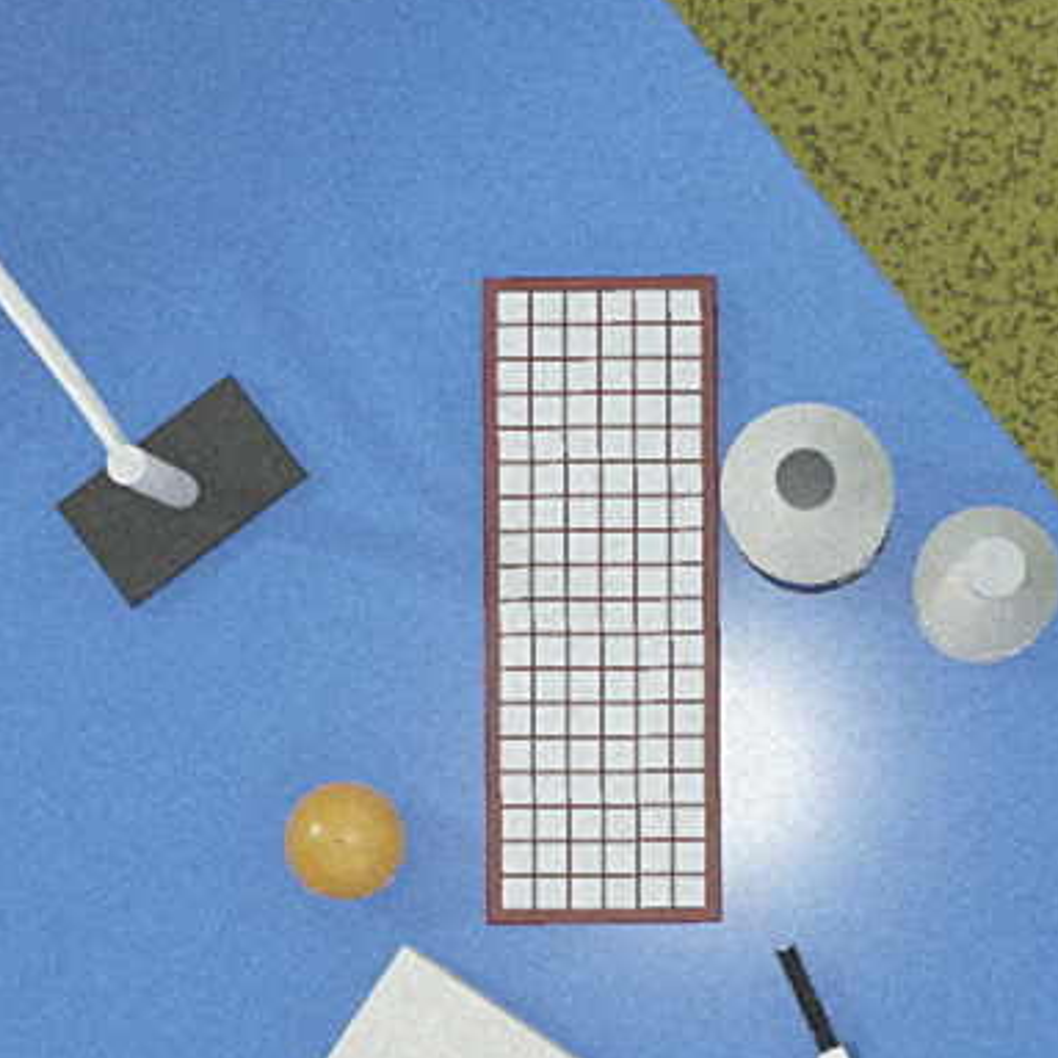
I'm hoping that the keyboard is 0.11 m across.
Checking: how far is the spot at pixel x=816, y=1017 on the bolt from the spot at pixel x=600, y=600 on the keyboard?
Straight line: 0.26 m.
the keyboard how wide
Somewhere near 0.13 m.
